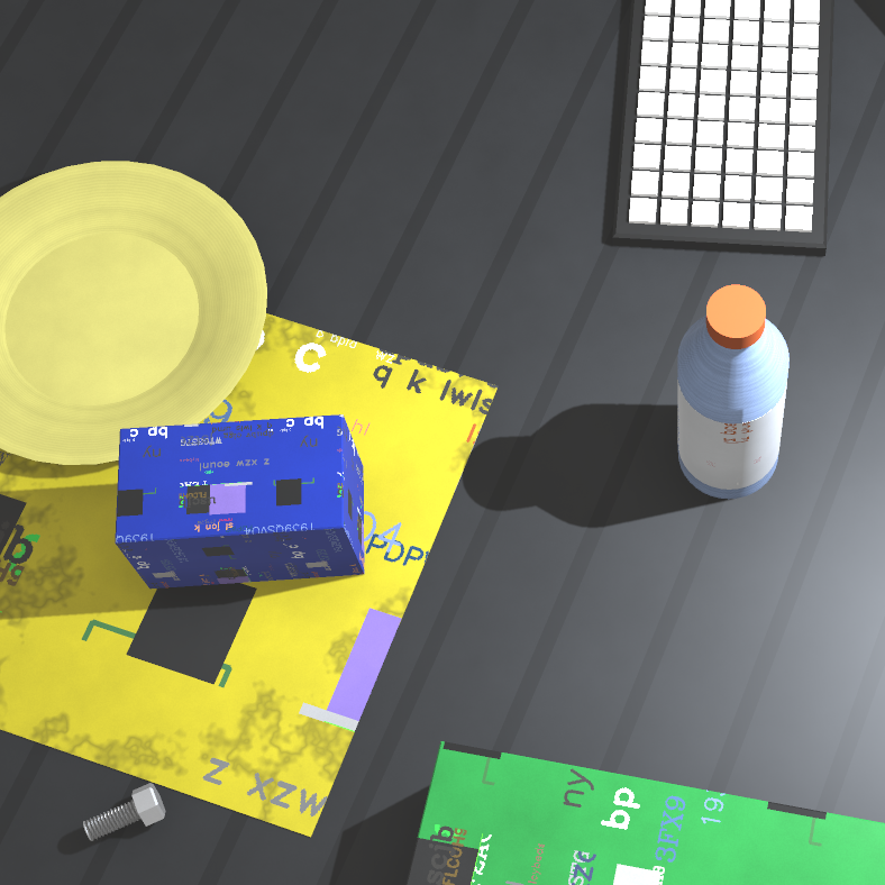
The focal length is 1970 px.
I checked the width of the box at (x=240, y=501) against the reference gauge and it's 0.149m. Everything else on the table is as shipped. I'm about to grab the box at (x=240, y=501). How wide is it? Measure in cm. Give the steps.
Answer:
Actual span ≈ 14.9 cm (given)
No estimate is needed, so the answer is 14.9 cm.
